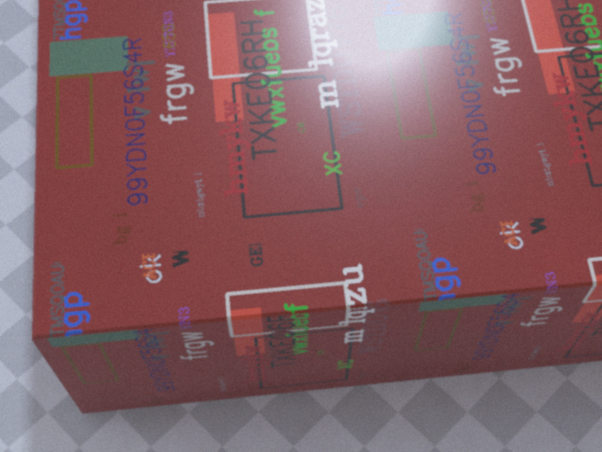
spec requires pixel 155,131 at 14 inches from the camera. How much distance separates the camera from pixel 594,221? roughly 10 inches
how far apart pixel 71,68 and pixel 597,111 roughly 6 inches
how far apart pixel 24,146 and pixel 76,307 roughly 5 inches
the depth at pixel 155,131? roughly 11 inches
